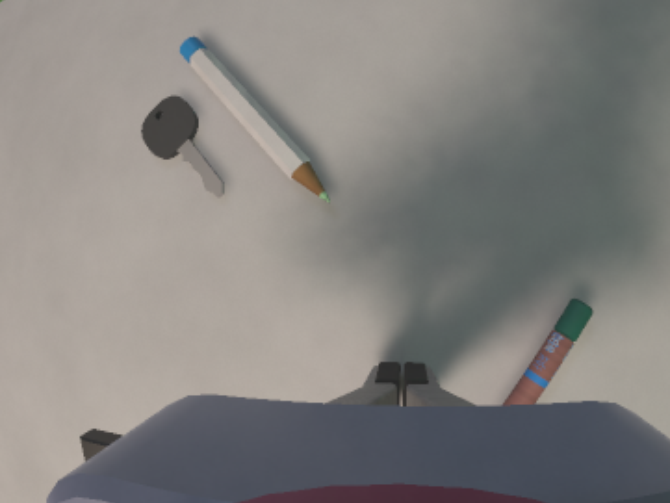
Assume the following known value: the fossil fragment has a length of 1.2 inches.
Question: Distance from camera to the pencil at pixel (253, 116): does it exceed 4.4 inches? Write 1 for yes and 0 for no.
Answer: 1

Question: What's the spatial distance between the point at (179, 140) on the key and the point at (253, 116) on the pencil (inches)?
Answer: 1.4 inches

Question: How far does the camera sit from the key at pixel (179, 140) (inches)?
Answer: 6.7 inches

